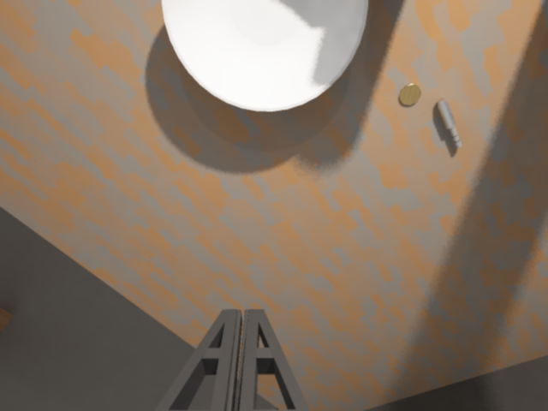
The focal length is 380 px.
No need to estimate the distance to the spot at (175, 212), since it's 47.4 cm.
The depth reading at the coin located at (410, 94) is 38 cm.
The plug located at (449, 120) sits 38.7 cm from the camera.
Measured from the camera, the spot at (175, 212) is 47.4 cm away.
